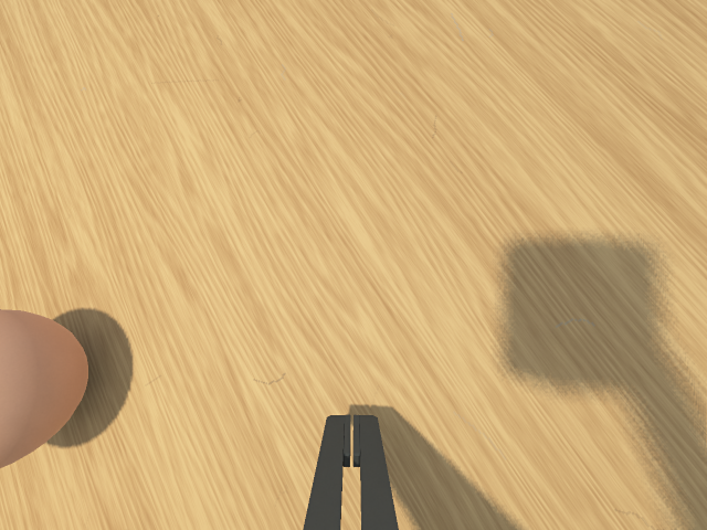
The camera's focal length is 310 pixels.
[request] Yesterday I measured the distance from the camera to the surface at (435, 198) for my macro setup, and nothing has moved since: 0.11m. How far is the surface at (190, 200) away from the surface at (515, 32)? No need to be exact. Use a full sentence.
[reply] The vector from the surface at (190, 200) to the surface at (515, 32) has a length of 0.14m.
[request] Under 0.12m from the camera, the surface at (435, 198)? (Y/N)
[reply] Y
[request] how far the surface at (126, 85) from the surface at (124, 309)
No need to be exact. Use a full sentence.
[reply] A straight line from the surface at (126, 85) to the surface at (124, 309) would be 0.1m long.
